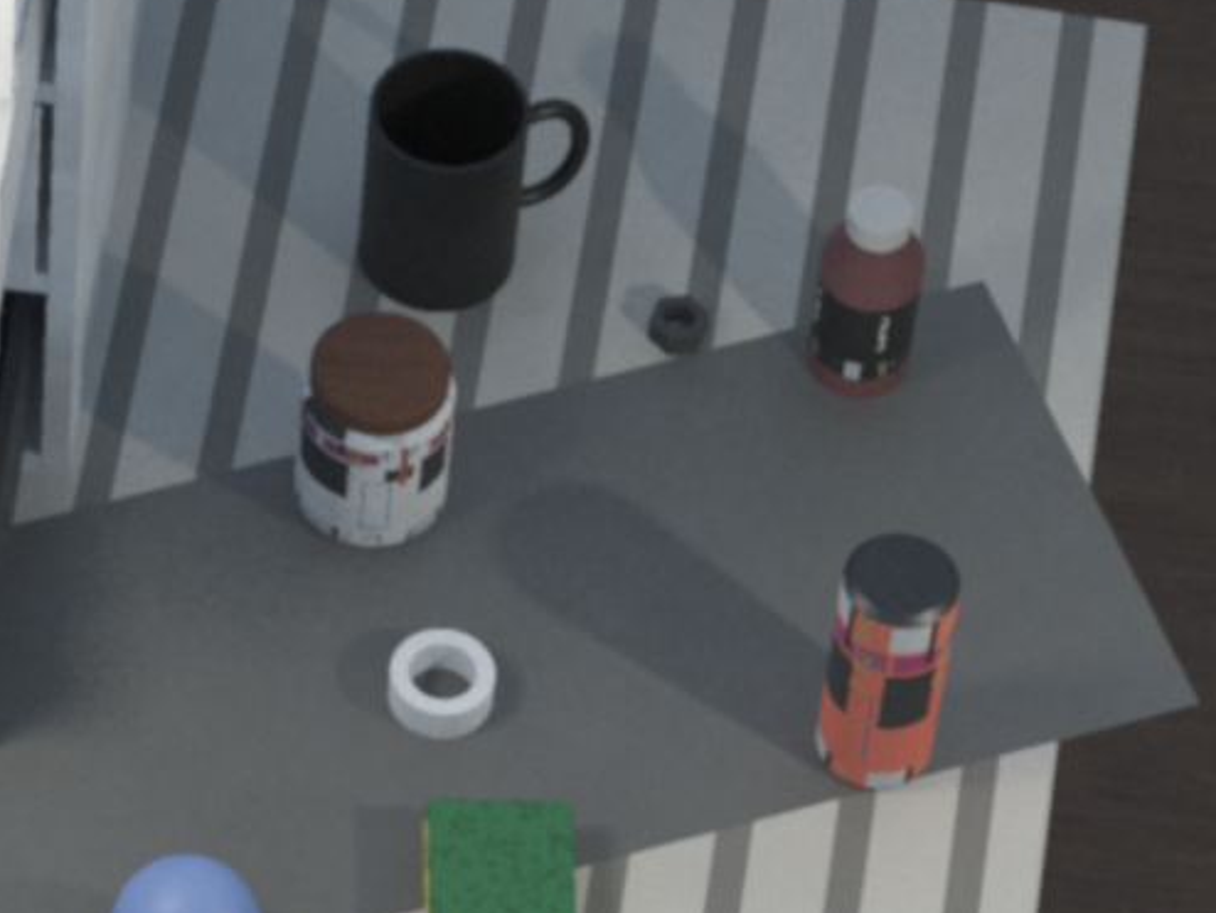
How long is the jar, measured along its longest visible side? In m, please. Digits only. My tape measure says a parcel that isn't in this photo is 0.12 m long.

0.11

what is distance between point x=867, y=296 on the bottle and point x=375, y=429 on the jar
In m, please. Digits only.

0.25

